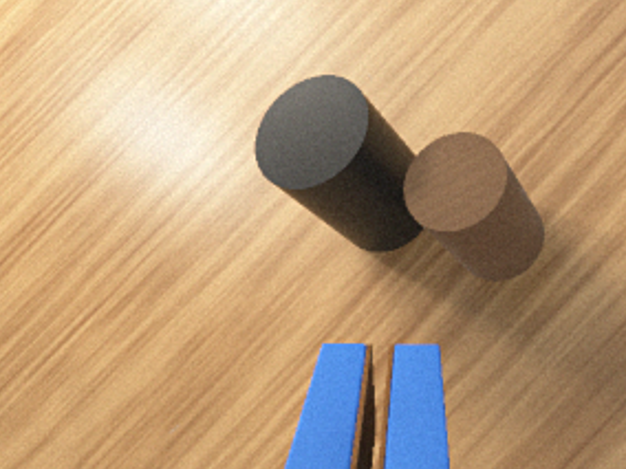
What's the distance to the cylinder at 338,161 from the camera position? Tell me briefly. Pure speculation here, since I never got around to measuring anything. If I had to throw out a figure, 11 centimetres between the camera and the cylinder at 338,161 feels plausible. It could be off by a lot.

26 centimetres or so.

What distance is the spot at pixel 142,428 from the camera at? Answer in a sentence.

I'd estimate 35 centimetres.

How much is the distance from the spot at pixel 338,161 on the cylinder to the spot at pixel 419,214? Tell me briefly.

Close to 4 centimetres.

